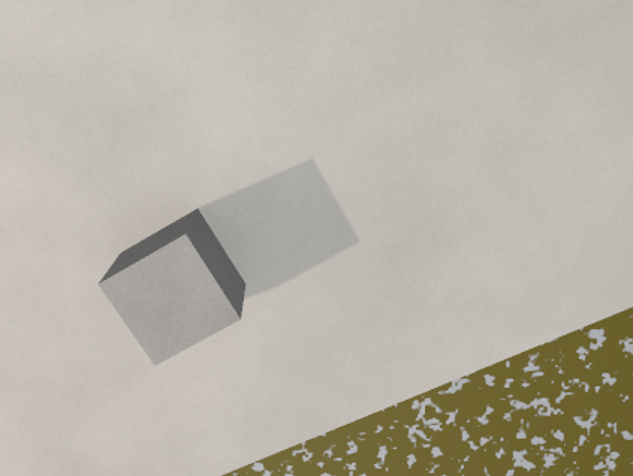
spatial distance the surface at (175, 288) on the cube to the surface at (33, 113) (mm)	58
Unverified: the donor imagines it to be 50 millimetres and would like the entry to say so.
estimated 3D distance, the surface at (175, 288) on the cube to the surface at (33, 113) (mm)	58
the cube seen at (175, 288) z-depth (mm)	161
